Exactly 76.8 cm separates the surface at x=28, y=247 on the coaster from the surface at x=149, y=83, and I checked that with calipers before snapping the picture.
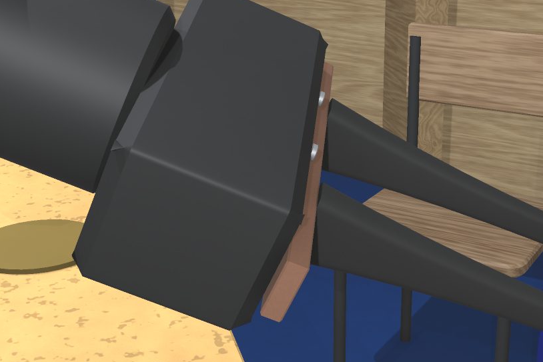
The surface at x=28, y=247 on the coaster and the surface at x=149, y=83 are 76.8 cm apart.
